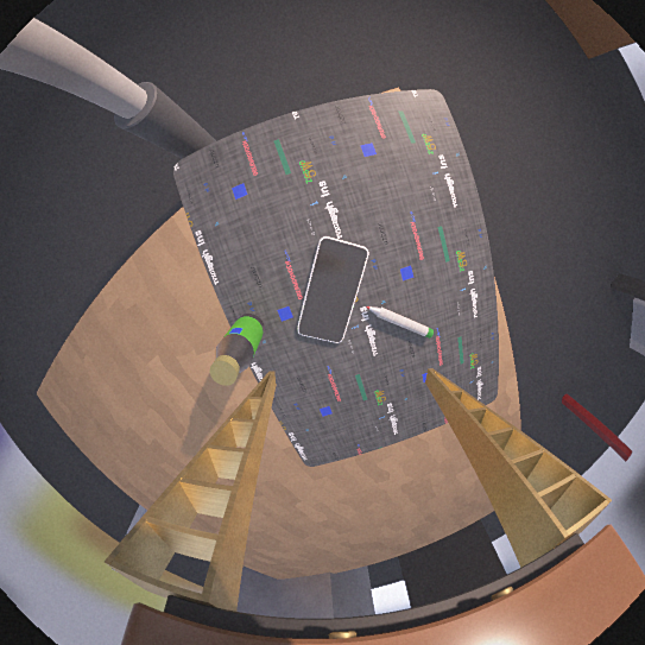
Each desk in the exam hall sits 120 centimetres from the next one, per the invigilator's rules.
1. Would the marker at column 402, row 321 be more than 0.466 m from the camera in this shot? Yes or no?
no
